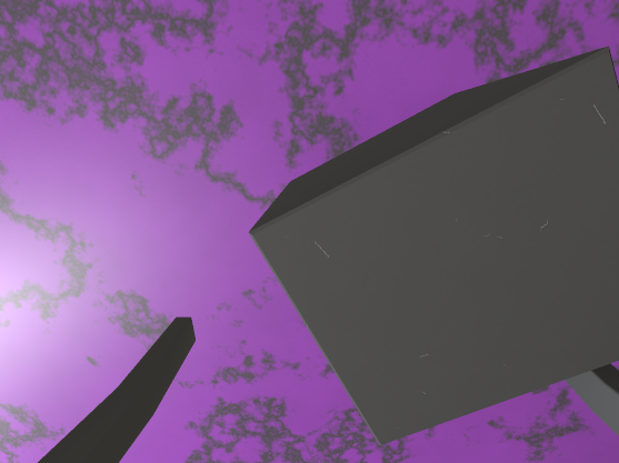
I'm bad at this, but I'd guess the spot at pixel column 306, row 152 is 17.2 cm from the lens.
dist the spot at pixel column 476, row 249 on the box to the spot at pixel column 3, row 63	19.1 cm
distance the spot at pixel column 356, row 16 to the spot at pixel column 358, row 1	0.5 cm
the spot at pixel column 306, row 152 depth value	14.1 cm
